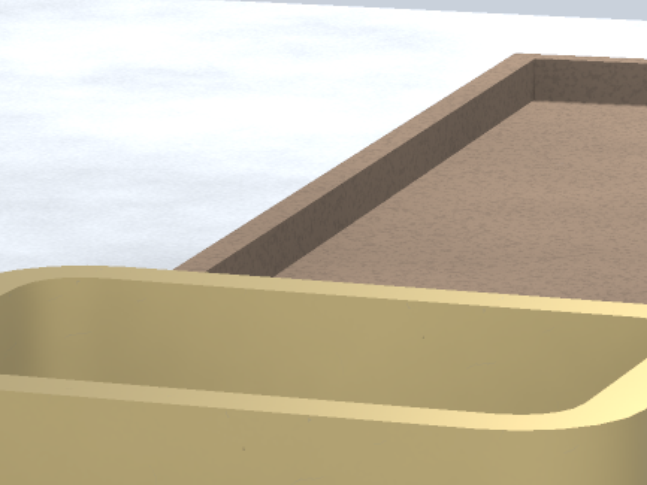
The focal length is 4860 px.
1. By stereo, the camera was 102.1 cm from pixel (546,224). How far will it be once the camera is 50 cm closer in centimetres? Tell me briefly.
That comes to 52.1 cm.
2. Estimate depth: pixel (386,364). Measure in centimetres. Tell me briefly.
The camera is 73.4 cm from pixel (386,364).
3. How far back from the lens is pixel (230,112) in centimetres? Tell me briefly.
Depth: 118.9 cm.
